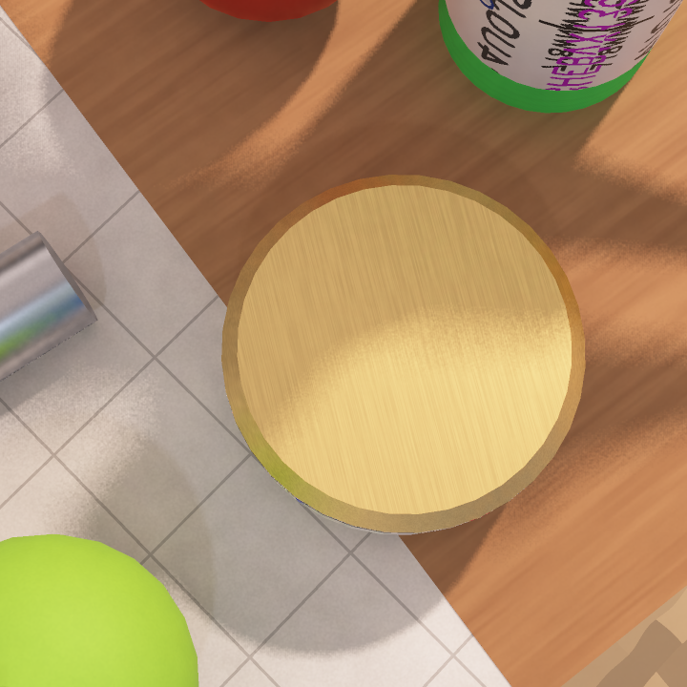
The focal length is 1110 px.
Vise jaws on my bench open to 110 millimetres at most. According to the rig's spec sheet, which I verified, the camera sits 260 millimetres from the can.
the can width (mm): 86
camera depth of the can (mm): 260
